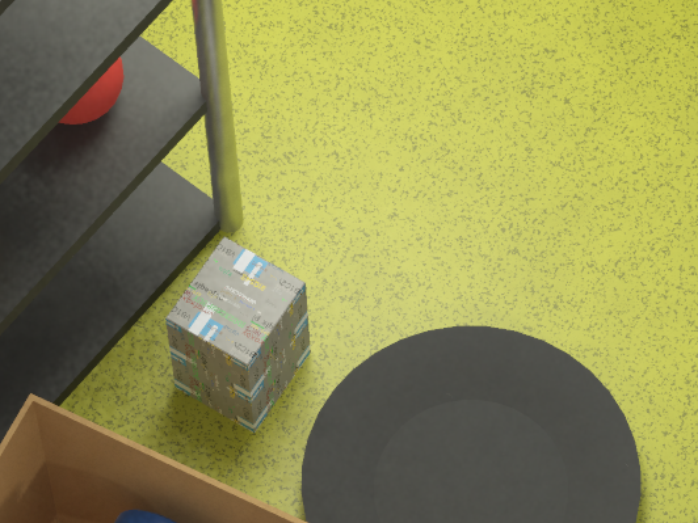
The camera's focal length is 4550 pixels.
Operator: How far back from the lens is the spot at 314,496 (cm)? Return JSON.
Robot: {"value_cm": 328}
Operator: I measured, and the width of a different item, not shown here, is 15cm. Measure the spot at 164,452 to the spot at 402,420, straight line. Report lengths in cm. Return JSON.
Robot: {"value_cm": 17}
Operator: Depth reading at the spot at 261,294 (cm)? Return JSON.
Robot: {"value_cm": 323}
